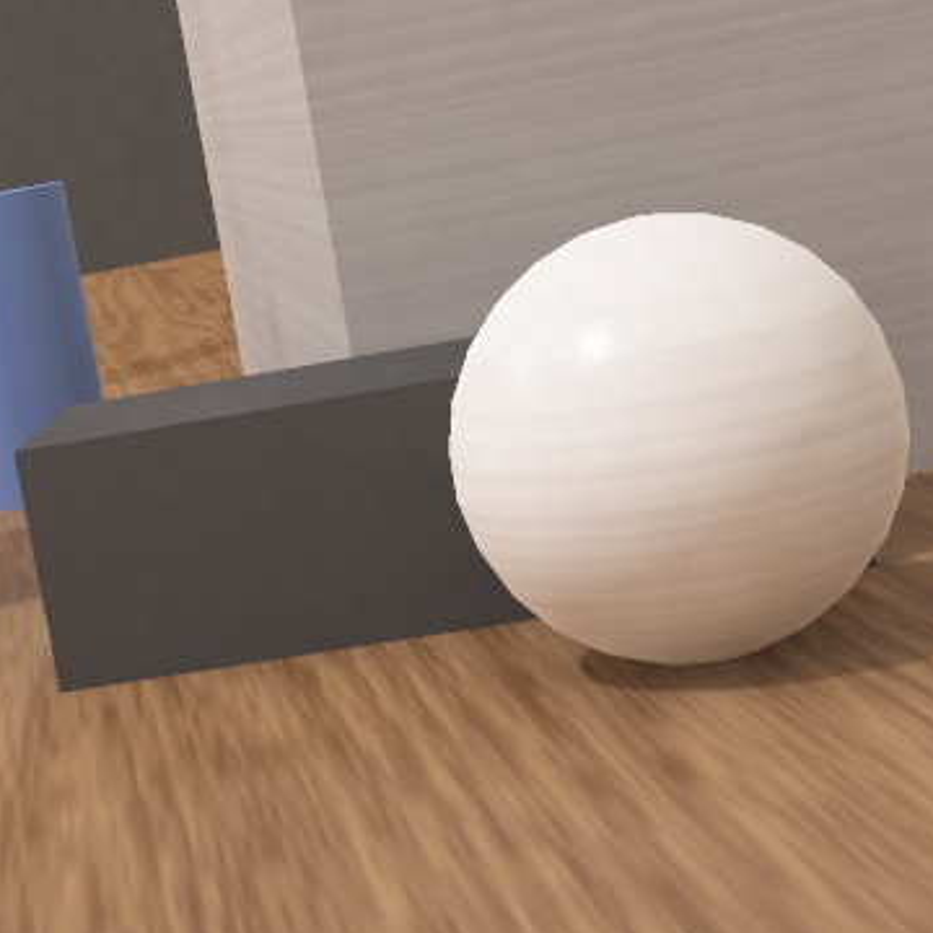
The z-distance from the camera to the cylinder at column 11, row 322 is 0.59 m.
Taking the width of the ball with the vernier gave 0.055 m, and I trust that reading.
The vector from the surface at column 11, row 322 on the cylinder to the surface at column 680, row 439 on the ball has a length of 0.298 m.
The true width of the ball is 0.055 m.
